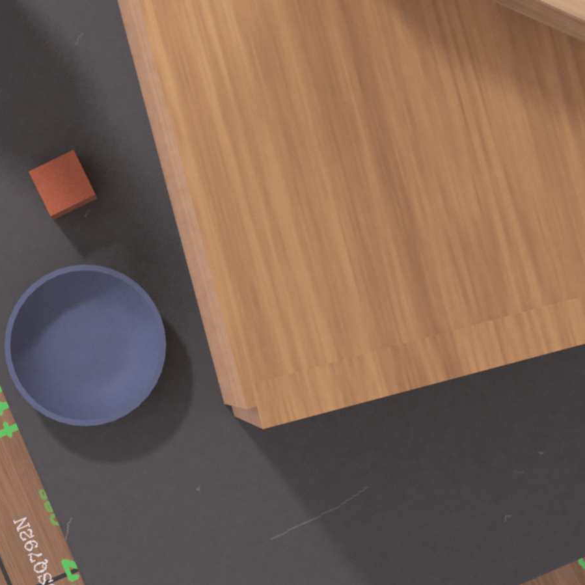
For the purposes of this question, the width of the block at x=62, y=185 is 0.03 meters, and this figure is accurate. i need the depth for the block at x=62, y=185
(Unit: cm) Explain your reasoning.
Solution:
True size = 3.0 cm (as stated)
Opposite edges: (41, 195), (85, 174)
Apparent size = √((85 - 41)² + (195 - 174)²) = 49 px
Focal length ≈ 2450 px
Distance from the camera = focal length × true size / apparent size = 2450 × 3.0 / 49 = 150.0 cm
